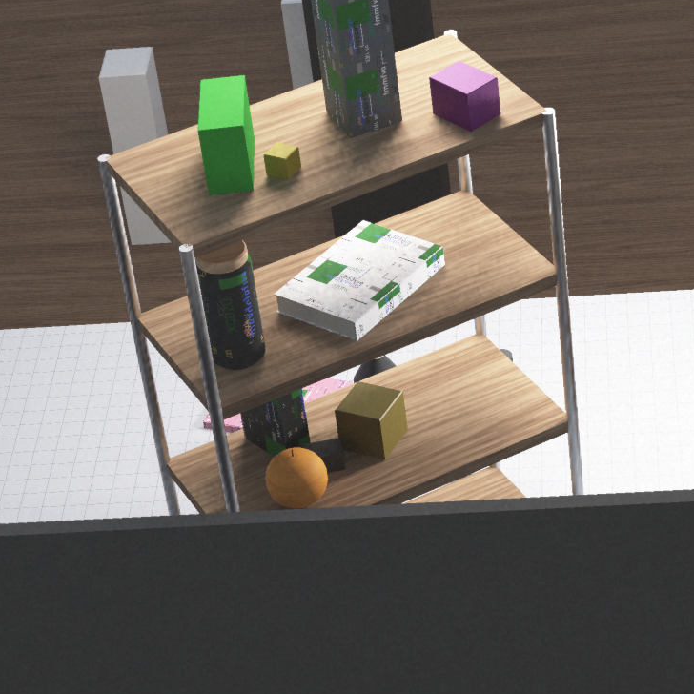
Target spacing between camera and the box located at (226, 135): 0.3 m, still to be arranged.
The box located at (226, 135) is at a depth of 2.9 m.
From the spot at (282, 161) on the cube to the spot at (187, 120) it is 3.4 m.
